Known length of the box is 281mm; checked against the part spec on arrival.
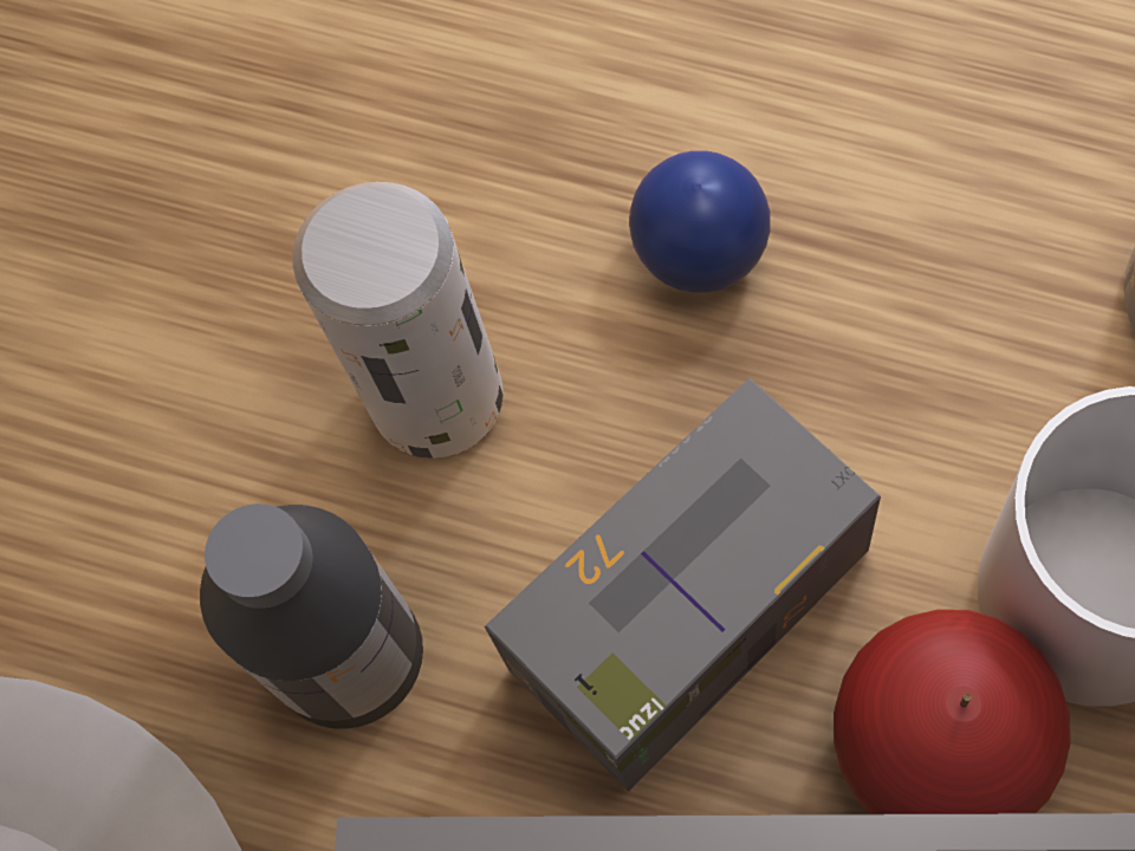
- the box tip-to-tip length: 281mm
